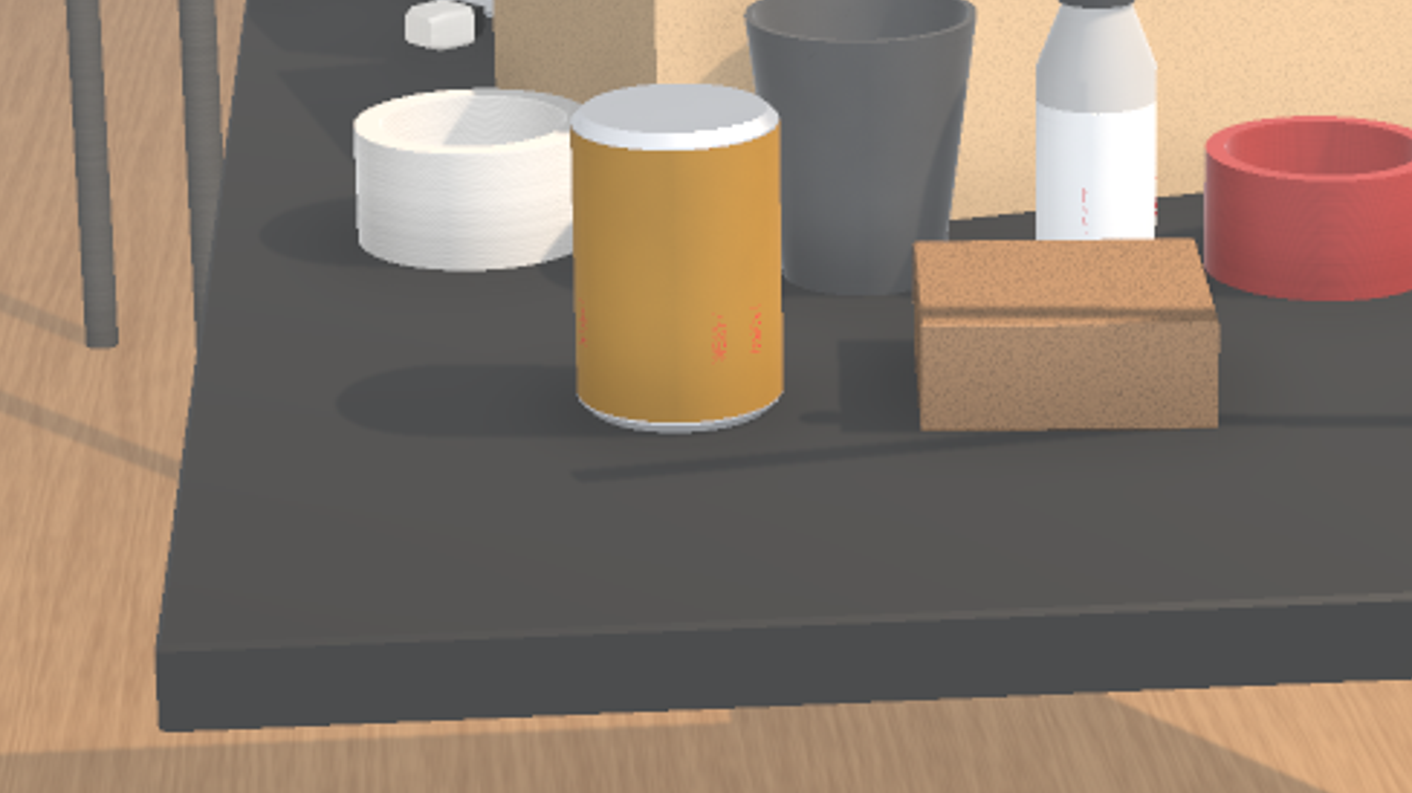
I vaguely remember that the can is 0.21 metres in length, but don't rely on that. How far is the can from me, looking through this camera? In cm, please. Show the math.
Real size ≈ 12.3 cm
Edges: (674, 84), (679, 429)
Size in pixels = √((679 − 674)² + (429 − 84)²) = 345 px
Focal length ≈ 4430 px
Depth = focal length × real size ÷ size in pixels = 4430 × 12.3 ÷ 345 = 157.9 cm
